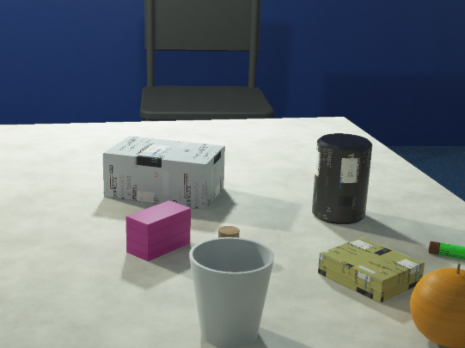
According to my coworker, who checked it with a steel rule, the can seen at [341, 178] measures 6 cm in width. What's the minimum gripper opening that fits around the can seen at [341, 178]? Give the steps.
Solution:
Actual span ≈ 6.0 cm (as stated)
Answer: 6.0 cm
